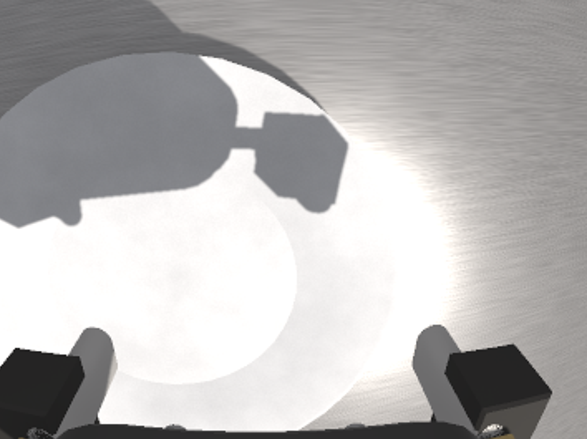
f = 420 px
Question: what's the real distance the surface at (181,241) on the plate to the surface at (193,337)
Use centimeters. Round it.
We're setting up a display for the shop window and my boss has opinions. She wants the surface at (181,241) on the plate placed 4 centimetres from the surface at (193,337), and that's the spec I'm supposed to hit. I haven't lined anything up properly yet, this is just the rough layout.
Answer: Estimated: 5 centimetres.

